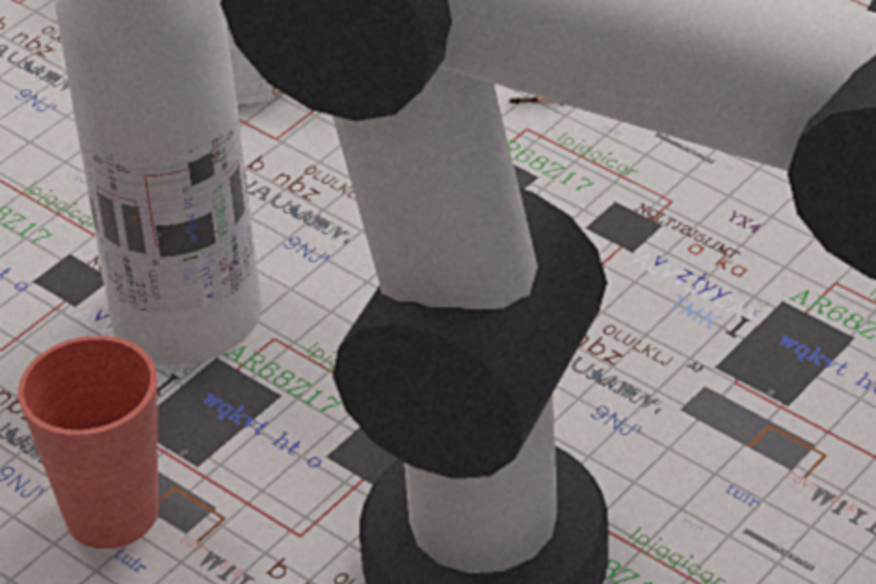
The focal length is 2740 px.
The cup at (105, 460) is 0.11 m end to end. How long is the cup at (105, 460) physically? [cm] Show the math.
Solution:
Physical size = 11.0 cm, as given
There's nothing to calculate: the length is 11.0 cm.
